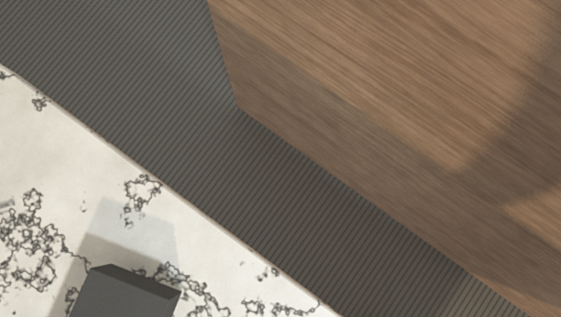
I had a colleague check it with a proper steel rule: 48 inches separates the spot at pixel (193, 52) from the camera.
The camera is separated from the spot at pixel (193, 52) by 48 inches.
